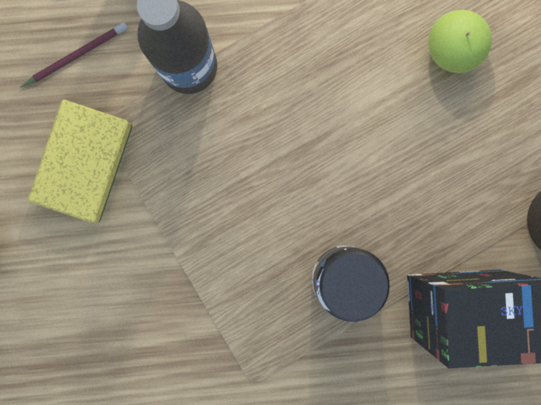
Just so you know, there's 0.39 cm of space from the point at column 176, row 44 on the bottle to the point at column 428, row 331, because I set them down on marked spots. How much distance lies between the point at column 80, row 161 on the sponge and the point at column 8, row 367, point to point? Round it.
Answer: 23 cm
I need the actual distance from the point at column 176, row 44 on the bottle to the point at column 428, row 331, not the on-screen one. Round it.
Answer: It looks closer to 34 cm, so I'd double-check that 0.39 cm.
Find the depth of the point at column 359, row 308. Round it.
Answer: 72 cm
